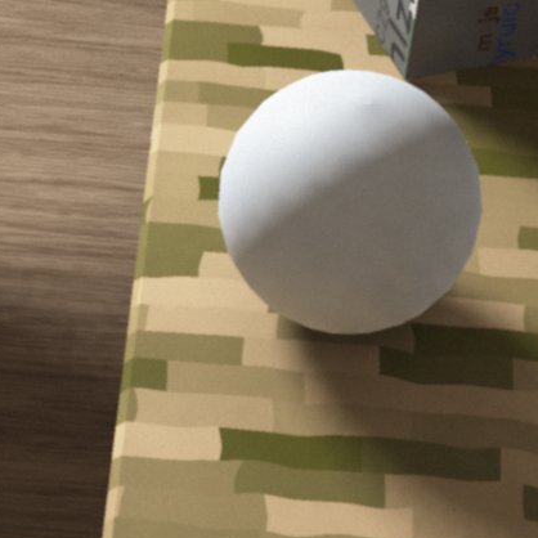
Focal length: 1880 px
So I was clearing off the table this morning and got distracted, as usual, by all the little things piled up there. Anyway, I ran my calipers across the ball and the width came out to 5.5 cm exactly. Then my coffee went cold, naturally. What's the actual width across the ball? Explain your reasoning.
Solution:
Actual size: about 5.5 cm (as stated)
There's nothing to calculate: the width is 5.5 cm.
